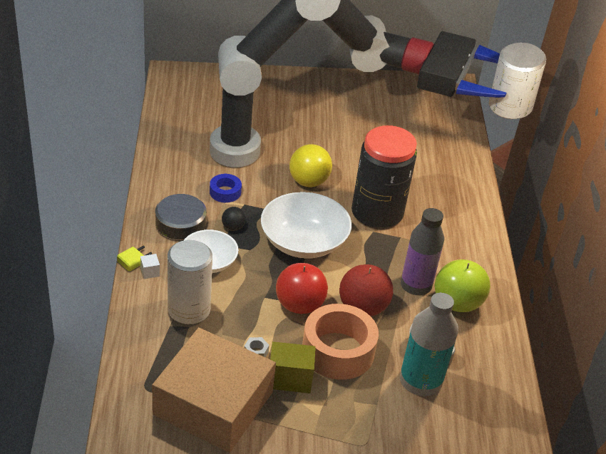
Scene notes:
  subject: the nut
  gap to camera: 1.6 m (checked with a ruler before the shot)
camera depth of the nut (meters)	1.6
